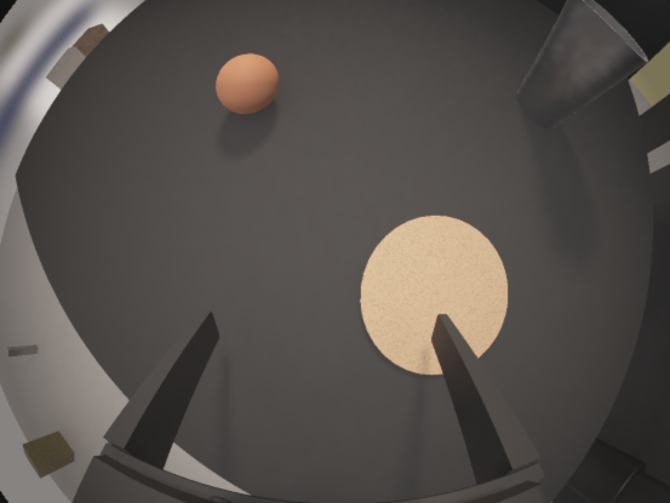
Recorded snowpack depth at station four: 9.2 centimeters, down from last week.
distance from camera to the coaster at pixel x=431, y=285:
13.2 centimeters
